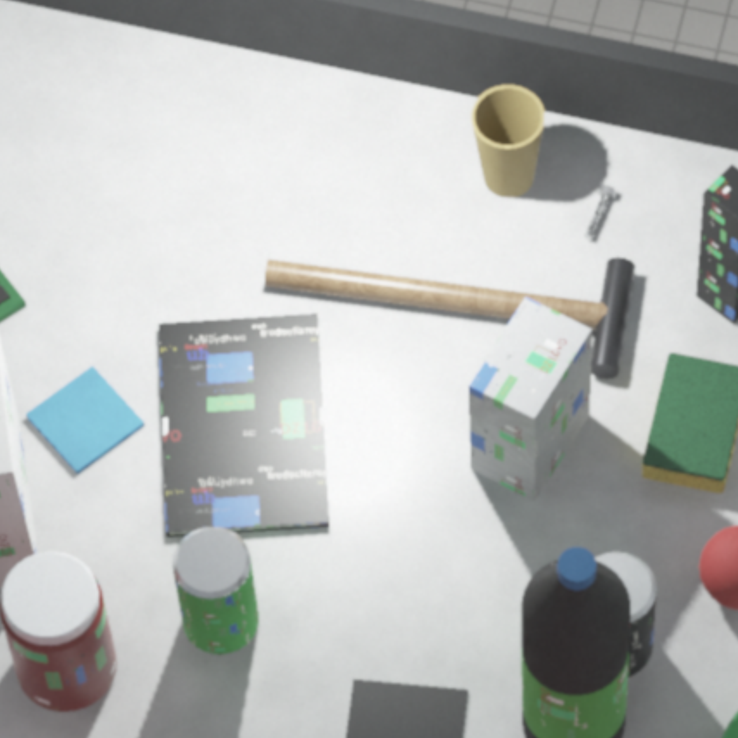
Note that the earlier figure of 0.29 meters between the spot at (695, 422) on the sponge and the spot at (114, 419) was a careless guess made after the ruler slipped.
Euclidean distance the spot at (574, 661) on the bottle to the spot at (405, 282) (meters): 0.52
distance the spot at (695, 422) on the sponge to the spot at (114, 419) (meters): 0.51
